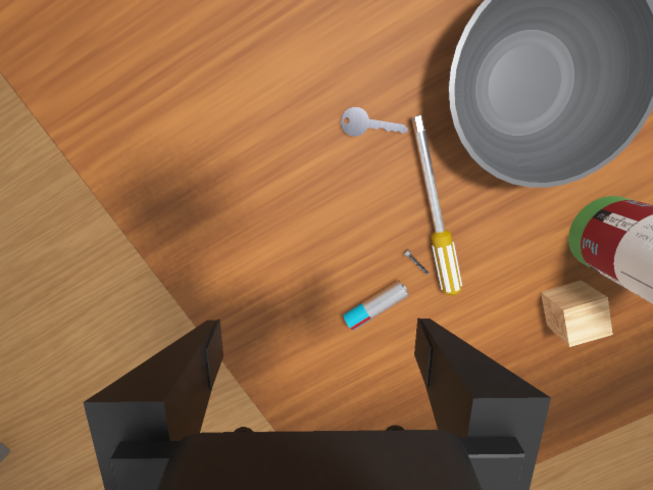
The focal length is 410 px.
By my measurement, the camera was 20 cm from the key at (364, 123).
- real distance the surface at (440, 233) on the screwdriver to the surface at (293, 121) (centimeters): 9.2
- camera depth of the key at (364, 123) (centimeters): 20
